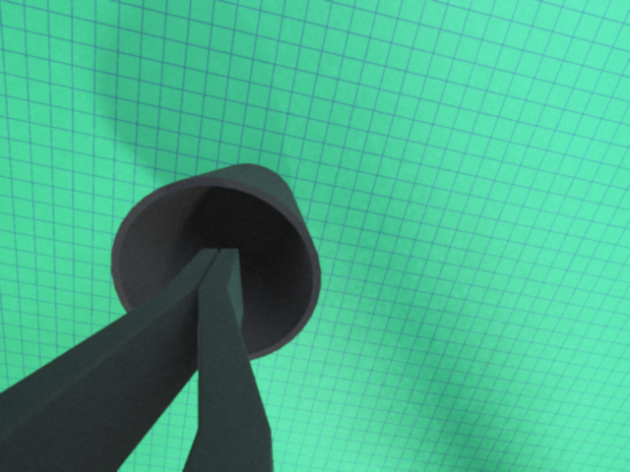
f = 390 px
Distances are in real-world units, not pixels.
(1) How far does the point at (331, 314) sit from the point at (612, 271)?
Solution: around 17.6 cm
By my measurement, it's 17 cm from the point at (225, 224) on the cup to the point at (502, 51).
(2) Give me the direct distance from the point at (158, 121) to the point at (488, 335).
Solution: around 23.9 cm
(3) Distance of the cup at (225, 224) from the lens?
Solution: around 22.2 cm
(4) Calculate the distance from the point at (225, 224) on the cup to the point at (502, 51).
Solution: 17 cm
